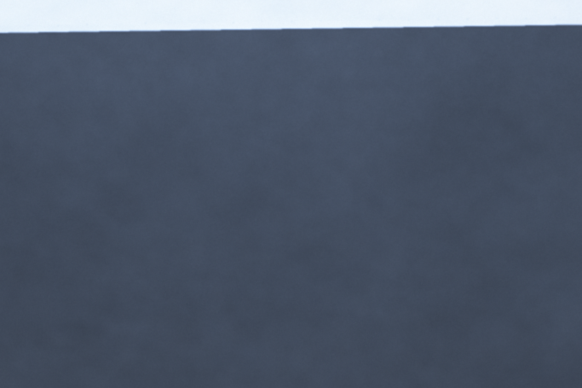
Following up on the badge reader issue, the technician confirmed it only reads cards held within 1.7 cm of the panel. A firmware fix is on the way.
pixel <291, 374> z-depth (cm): 66.3
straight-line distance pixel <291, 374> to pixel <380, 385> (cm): 4
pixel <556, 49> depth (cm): 52.7
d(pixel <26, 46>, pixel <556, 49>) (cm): 19.2
